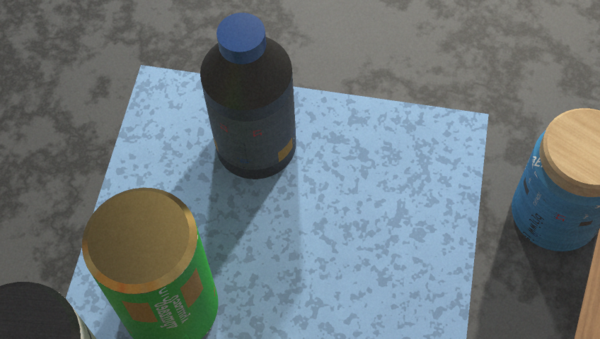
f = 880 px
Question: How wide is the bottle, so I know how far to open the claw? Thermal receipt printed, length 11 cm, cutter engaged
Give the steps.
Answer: Depth ≈ 58.4 cm
Edge pixels: (204, 99), (293, 92)
Size in the image = √((293 - 204)² + (99 - 92)²) = 89 px
Real size = depth · size in the image / focal length = 58.4 · 89 / 880 = 5.9 cm
